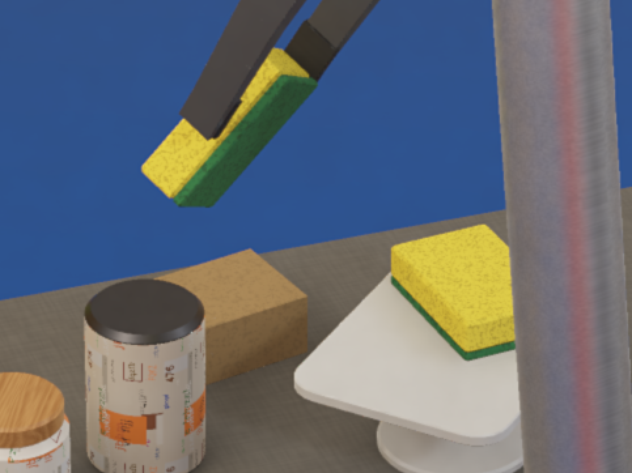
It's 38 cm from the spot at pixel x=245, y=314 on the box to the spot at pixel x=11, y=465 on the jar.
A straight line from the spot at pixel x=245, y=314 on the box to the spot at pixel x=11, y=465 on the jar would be 38 cm long.
